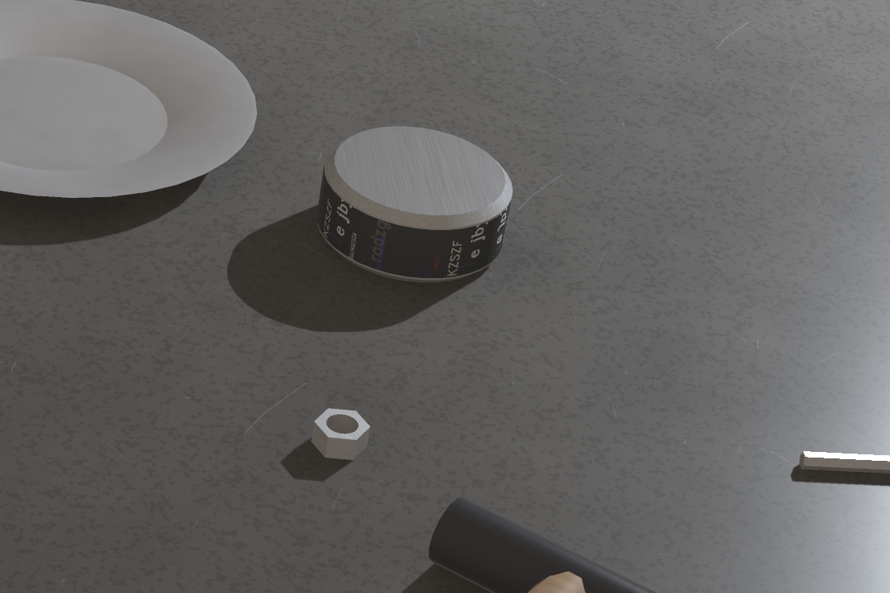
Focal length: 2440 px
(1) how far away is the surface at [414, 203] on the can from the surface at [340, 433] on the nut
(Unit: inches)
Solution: 5.7
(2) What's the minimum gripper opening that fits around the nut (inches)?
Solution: 0.9
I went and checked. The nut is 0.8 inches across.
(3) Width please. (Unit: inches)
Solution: 0.8
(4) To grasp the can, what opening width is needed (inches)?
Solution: 3.1
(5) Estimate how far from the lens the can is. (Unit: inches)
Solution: 39.3
